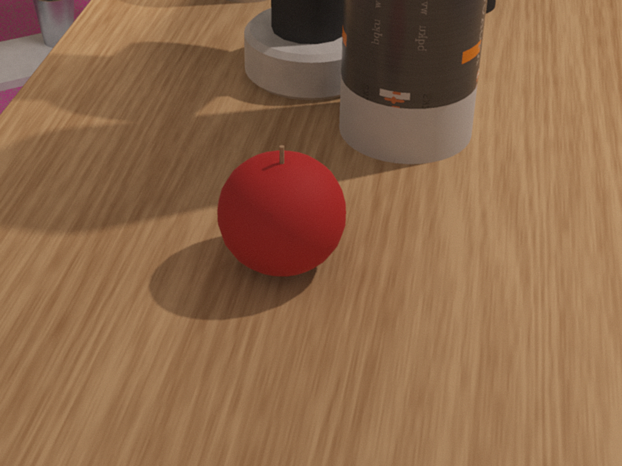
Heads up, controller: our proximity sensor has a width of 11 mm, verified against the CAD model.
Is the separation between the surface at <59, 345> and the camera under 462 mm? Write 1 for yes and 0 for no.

0

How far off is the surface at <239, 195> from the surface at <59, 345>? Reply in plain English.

It comes to 120 mm.

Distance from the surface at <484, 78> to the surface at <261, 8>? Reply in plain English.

Roughly 200 mm in a straight line.

